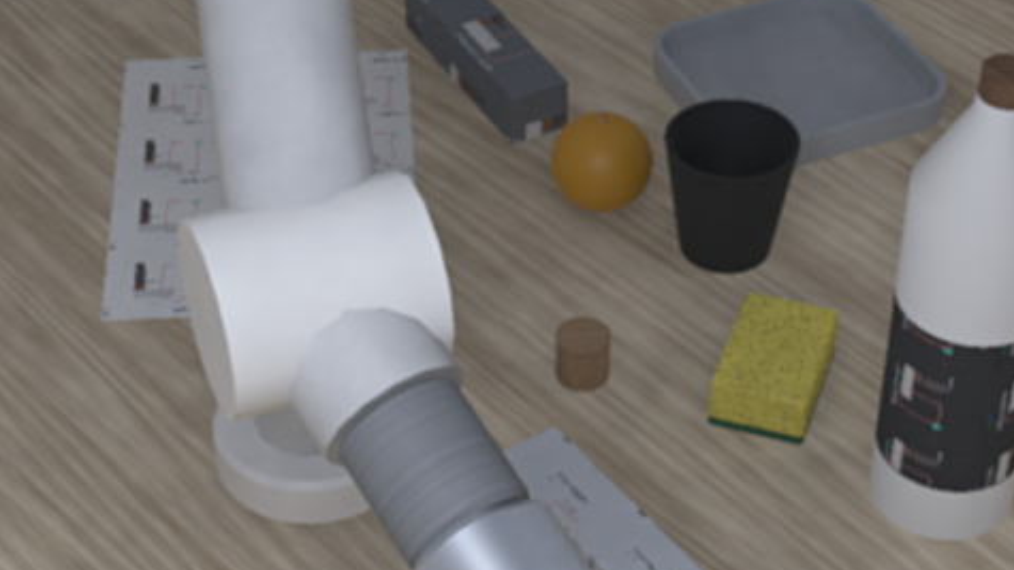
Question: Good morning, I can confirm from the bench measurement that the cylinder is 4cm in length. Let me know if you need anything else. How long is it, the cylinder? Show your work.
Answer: Real span: about 4.0 cm (your figure)
Answer: 4.0 cm
